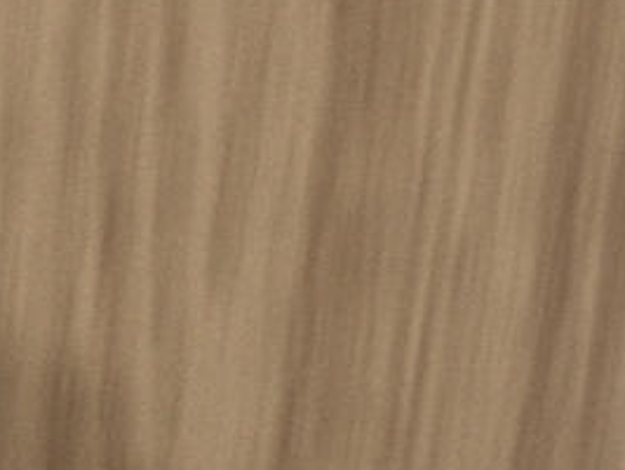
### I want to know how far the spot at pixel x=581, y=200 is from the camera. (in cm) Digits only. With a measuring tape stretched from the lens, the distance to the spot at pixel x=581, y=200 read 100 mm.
10

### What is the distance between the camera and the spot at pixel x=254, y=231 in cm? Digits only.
9.7

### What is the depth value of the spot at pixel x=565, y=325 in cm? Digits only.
10.1

